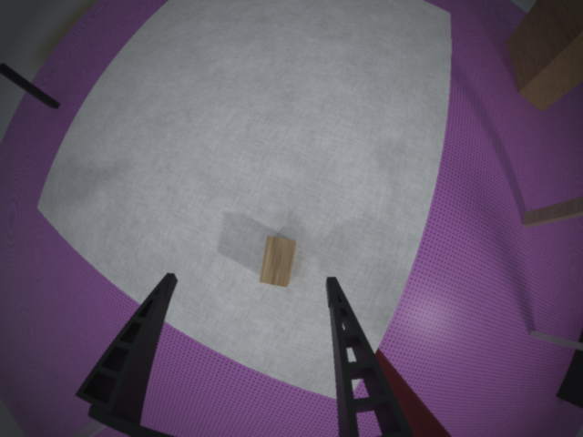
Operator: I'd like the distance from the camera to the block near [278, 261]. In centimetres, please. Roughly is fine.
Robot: 28 cm.
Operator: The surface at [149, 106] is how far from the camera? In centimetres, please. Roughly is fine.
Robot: 39 cm.
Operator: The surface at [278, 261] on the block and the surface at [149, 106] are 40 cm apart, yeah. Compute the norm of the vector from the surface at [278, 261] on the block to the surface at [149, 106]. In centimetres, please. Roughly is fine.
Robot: 40 cm.
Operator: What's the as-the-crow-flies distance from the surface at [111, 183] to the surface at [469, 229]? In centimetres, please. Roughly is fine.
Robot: 144 cm.
